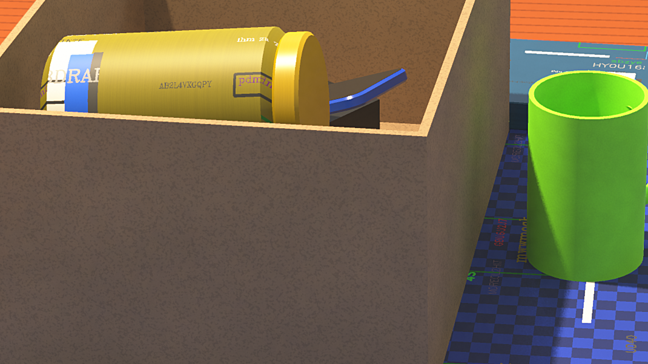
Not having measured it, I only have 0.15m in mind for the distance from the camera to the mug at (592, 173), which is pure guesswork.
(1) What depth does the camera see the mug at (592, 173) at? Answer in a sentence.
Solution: The camera is 1.4m from the mug at (592, 173).
